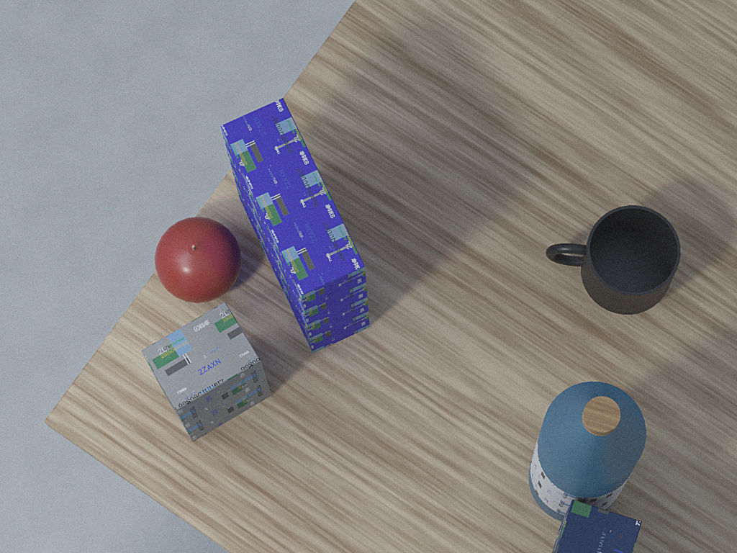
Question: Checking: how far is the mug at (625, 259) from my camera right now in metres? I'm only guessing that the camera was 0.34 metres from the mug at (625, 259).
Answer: The camera is 2.15 metres from the mug at (625, 259).

